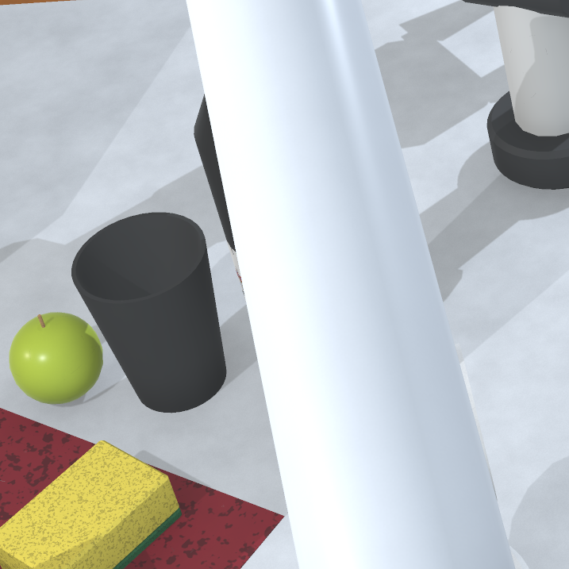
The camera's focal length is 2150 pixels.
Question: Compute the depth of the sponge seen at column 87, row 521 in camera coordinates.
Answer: 1.3 metres

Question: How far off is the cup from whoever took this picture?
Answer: 1.4 metres

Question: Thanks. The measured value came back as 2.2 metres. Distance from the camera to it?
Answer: 2.2 metres

